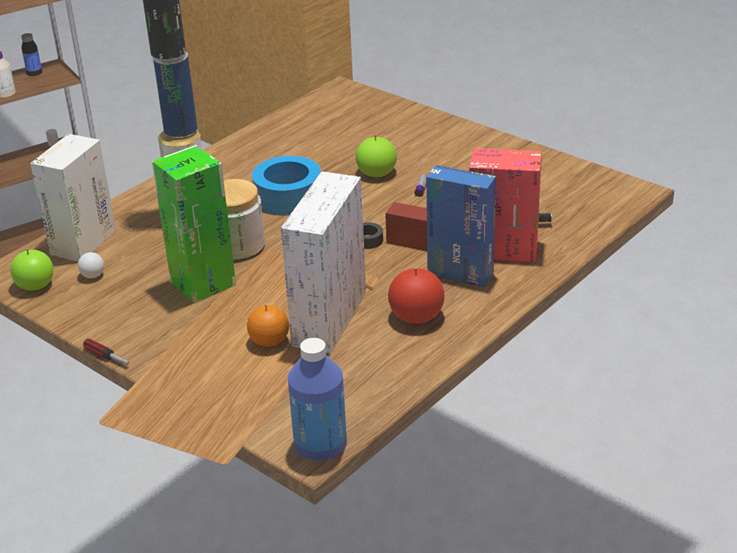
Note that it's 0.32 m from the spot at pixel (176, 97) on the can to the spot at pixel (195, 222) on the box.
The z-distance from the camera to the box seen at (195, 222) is 2.43 m.
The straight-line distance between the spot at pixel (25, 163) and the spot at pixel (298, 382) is 3.03 m.
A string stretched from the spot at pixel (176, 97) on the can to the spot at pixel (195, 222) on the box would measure 0.32 m.
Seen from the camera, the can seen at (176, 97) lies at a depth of 2.59 m.
